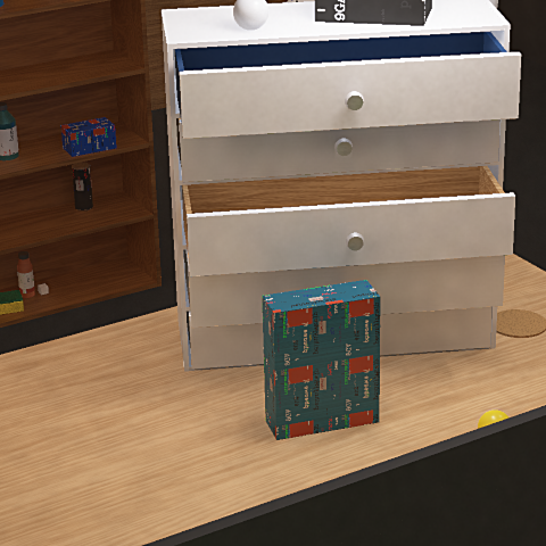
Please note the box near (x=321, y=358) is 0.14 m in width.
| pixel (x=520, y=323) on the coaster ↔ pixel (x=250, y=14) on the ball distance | 0.6 m |
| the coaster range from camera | 2.15 m |
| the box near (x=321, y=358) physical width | 0.14 m |
